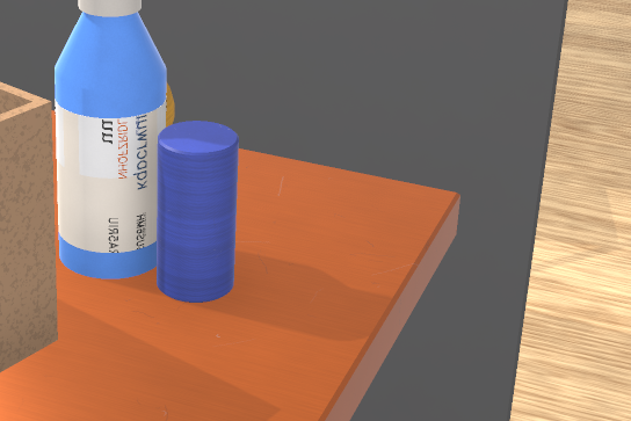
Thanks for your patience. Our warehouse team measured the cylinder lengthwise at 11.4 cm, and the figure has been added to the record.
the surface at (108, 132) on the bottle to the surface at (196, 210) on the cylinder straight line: 7.3 cm.
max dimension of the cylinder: 11.4 cm.
